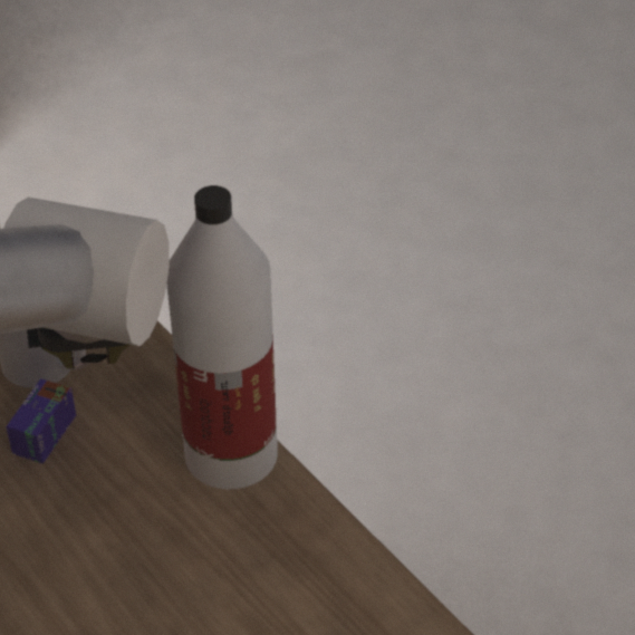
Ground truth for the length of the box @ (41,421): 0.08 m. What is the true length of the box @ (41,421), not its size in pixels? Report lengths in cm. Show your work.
Actual size ~ 8.0 cm (your figure)
Answer: 8.0 cm
